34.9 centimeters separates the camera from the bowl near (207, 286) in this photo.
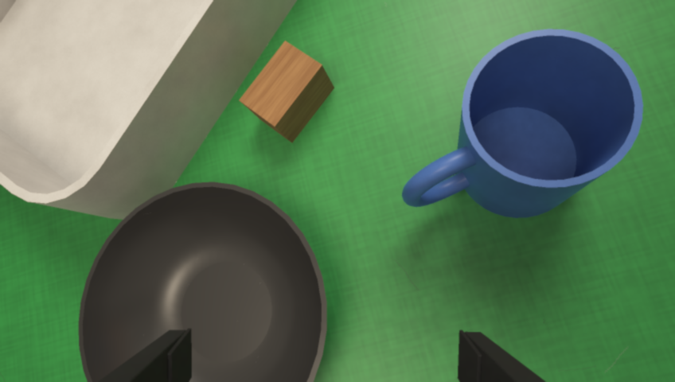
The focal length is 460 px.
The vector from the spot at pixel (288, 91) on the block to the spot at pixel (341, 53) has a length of 6.9 centimeters.
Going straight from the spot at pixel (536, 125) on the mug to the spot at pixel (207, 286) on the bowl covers 26.8 centimeters.
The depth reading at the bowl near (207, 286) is 34.9 centimeters.
